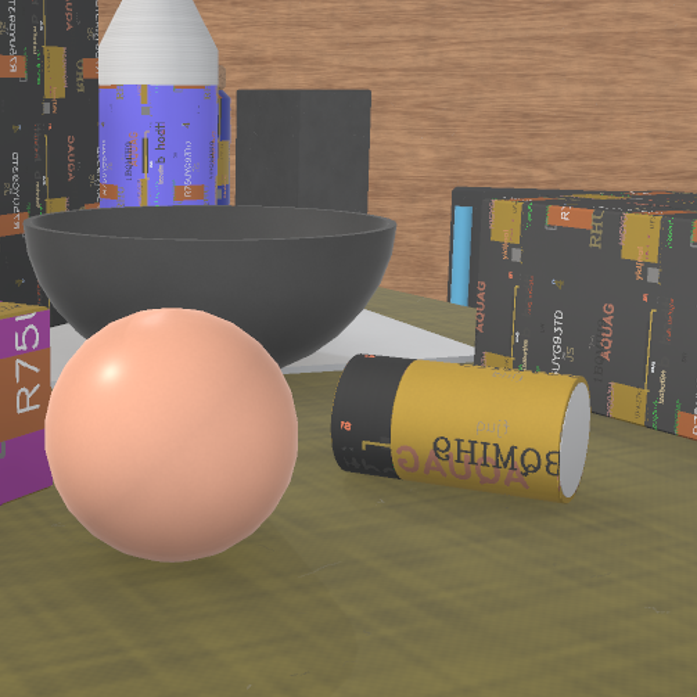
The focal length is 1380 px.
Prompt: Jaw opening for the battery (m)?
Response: About 0.032 m

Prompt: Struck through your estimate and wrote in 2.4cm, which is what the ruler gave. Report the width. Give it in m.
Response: 0.024 m

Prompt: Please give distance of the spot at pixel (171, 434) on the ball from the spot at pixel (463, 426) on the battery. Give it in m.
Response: About 0.076 m

